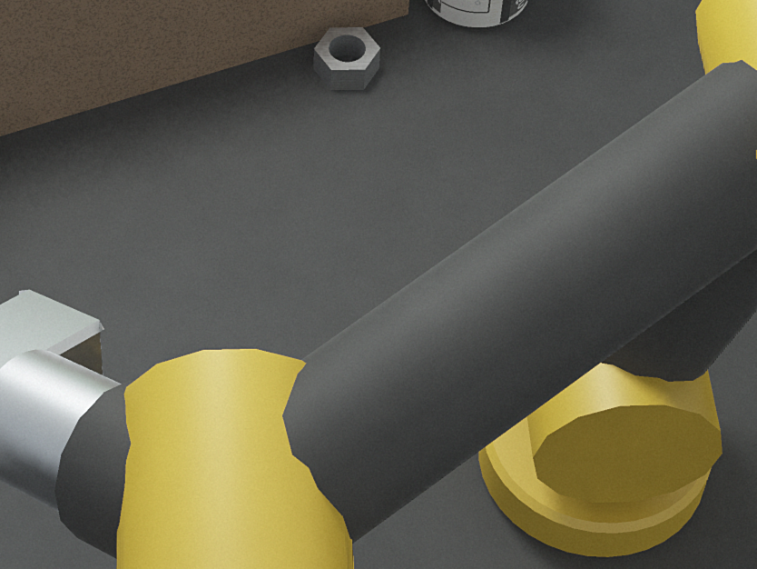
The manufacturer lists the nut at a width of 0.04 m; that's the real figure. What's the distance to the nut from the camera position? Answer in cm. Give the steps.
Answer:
Real size = 4.0 cm (from the question)
Endpoints: (314, 58), (378, 58)
Size in the image = 378 − 314 = 64 px
Focal length ≈ 2010 px
Distance = focal length × real size ÷ size in the image = 2010 × 4.0 ÷ 64 = 125.6 cm
